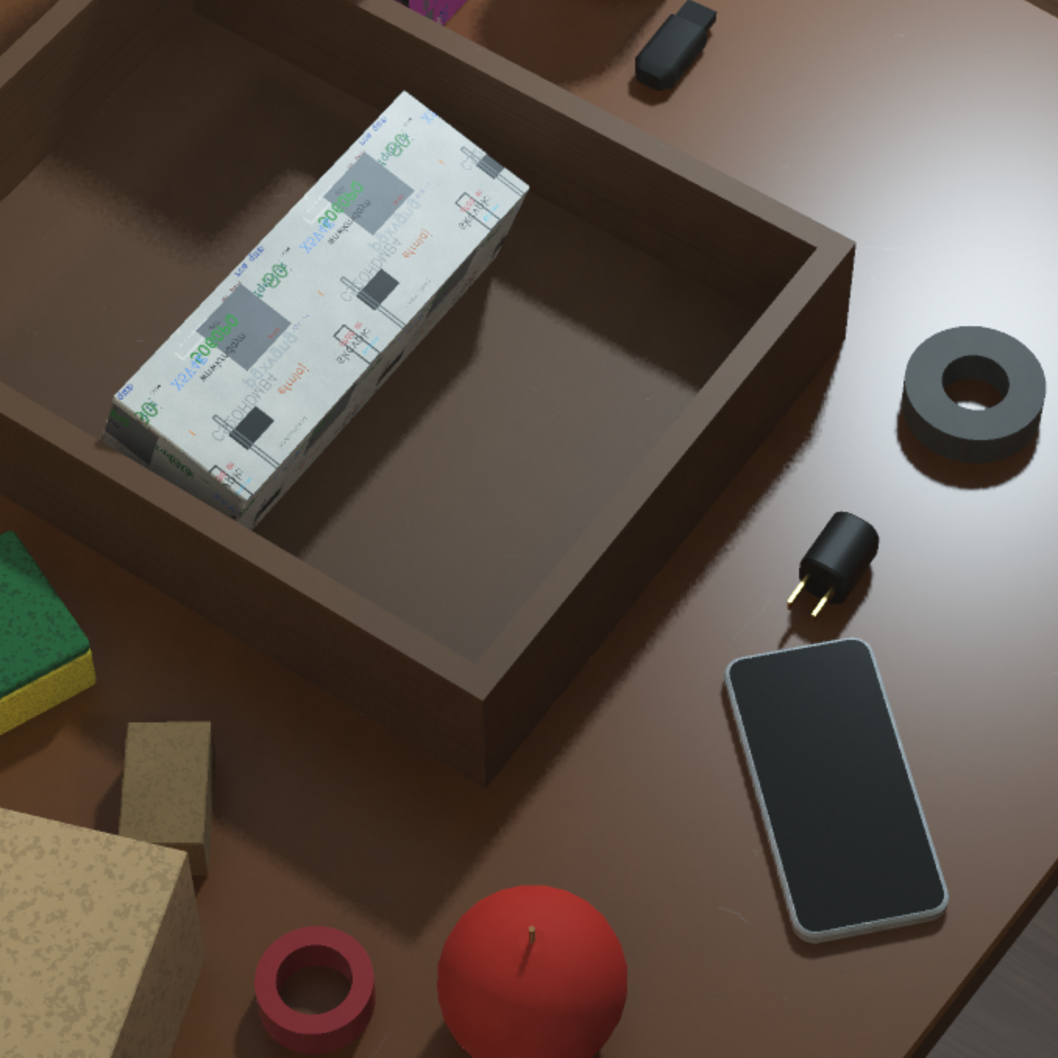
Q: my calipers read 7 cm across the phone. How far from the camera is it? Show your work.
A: True span: about 7.0 cm, as given
Opposite edges: (761, 810), (908, 768)
Span in pixels = sqrt((908 - 761)^2 + (810 - 768)^2) = 153 px
Focal length: about 3440 px
Depth = focal length * true span / span in pixels = 3440 * 7.0 / 153 = 157.4 cm
